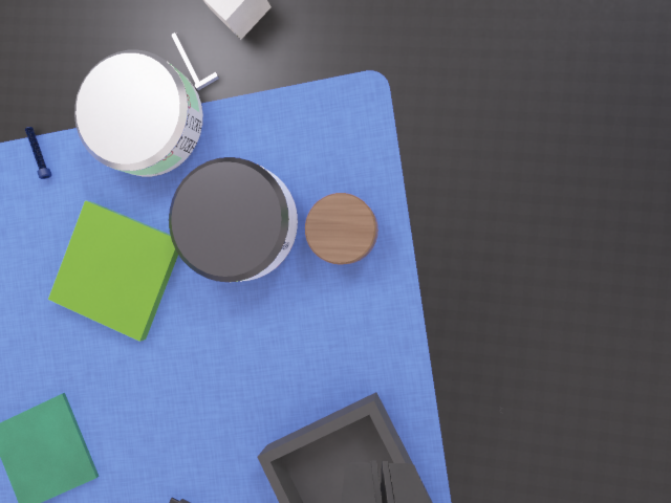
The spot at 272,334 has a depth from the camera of 390 mm.
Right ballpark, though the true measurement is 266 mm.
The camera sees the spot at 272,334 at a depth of 266 mm.
